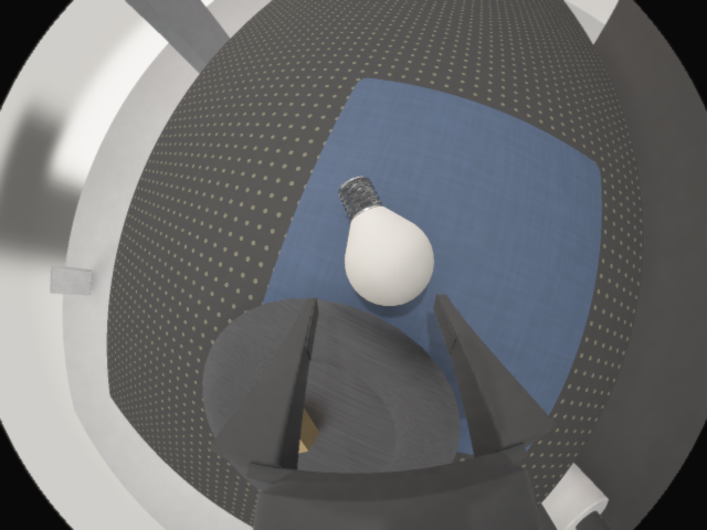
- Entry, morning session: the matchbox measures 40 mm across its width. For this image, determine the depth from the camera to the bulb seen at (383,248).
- 128 mm
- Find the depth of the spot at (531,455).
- 138 mm
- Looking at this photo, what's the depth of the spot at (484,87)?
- 183 mm
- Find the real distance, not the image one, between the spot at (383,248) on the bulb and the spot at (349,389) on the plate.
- 121 mm
